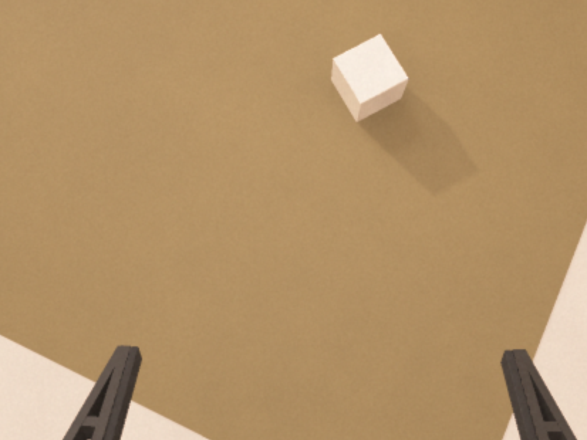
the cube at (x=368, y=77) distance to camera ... 22.3 cm
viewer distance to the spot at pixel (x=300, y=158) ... 23.9 cm
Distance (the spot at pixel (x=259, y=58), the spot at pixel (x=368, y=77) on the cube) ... 4.9 cm
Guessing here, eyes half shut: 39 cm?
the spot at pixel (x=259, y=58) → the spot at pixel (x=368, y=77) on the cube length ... 4.9 cm
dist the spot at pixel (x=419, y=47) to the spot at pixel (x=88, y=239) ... 15 cm
